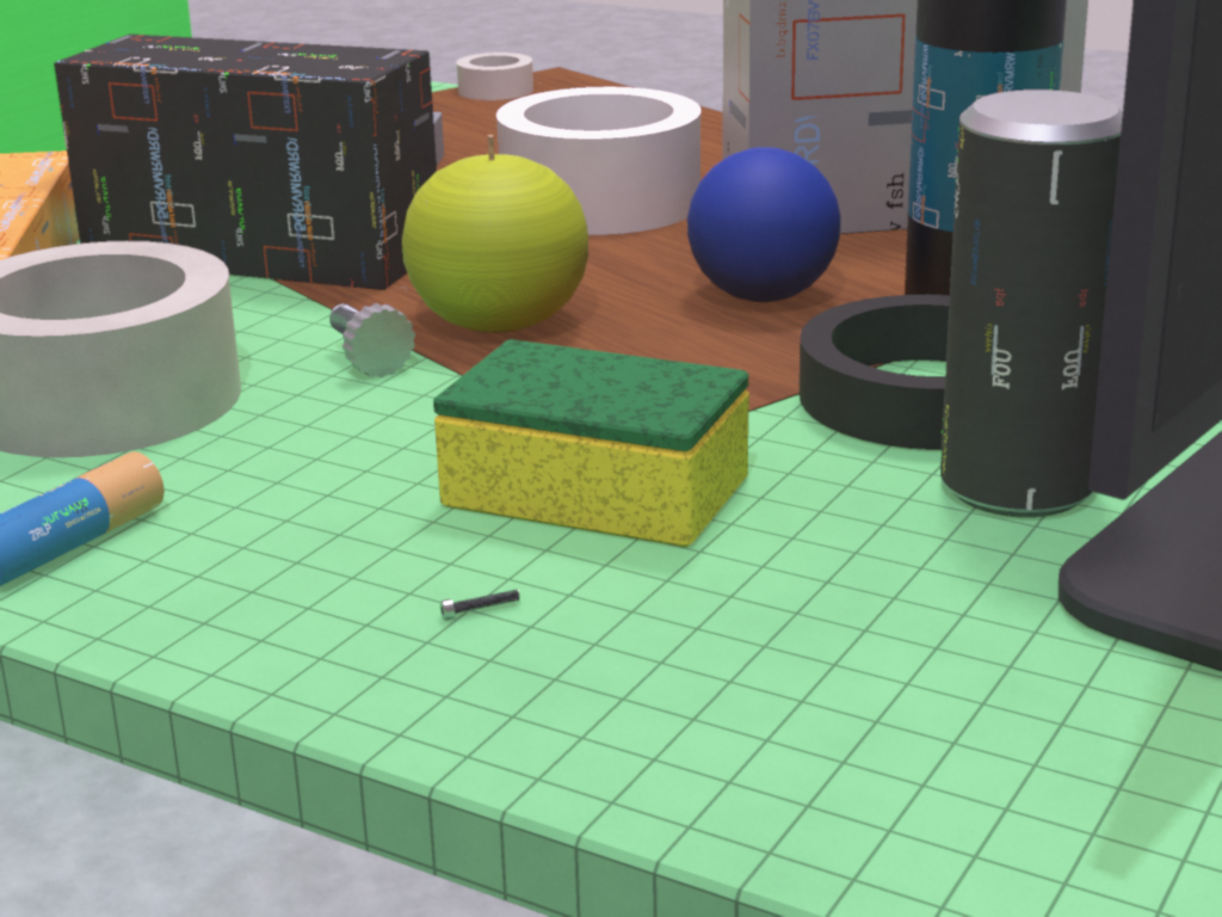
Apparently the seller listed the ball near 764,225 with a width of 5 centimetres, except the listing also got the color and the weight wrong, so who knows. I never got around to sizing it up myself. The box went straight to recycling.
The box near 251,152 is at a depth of 85 centimetres.
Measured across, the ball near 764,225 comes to 6 centimetres.
